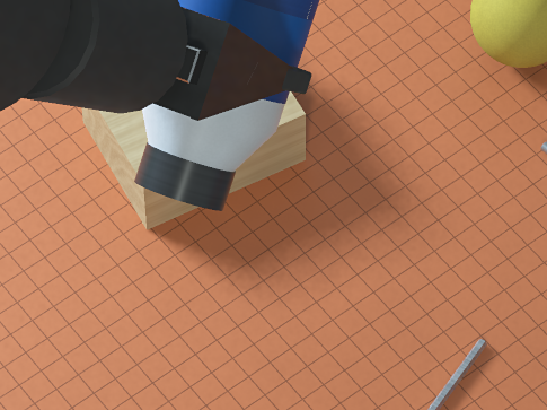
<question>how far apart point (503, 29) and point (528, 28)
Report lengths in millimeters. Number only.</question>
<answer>9</answer>
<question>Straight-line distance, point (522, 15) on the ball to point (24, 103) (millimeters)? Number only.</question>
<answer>192</answer>
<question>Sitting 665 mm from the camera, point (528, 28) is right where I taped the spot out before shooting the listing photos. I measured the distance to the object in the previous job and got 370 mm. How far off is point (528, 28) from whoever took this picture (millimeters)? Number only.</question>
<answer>665</answer>
